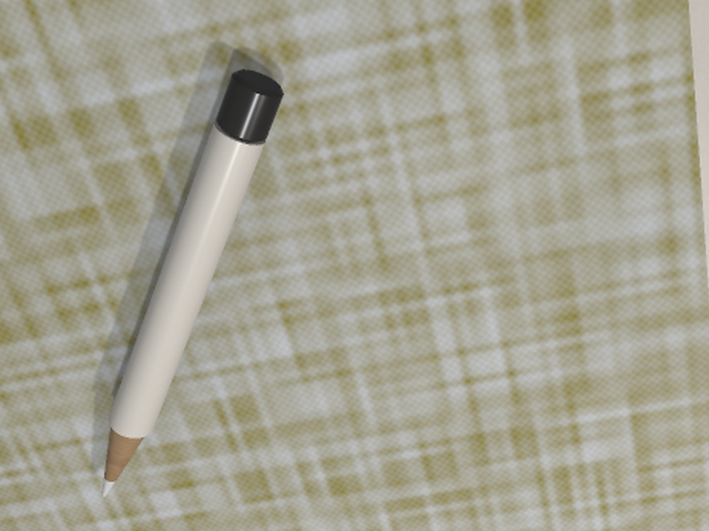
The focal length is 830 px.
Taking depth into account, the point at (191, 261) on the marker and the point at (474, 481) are 99 mm apart.
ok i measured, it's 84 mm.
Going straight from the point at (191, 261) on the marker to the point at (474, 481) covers 84 mm.
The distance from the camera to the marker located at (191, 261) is 159 mm.
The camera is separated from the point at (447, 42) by 146 mm.
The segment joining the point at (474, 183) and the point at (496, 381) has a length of 46 mm.
